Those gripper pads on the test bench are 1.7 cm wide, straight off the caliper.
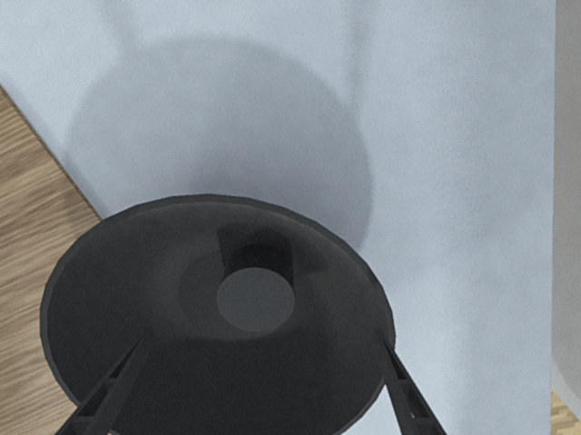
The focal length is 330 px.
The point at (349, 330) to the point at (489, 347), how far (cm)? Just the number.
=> 10.8
